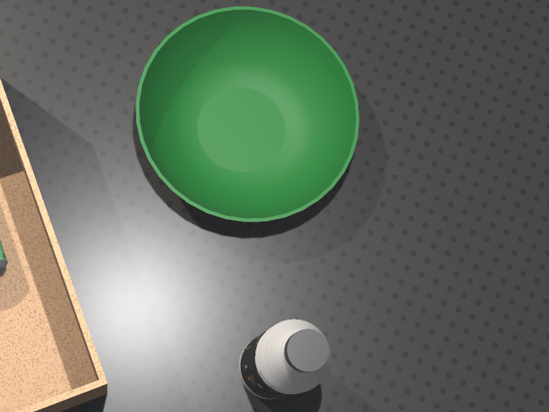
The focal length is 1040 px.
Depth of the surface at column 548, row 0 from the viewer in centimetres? Looks like 103.1 centimeters.
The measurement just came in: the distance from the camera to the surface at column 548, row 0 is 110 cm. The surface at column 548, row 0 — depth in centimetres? Depth: 110 centimeters.
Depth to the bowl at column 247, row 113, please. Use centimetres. Depth: 101.6 centimeters.
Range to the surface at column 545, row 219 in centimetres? The camera is 104.6 centimeters from the surface at column 545, row 219.
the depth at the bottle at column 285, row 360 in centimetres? 80.6 centimeters.
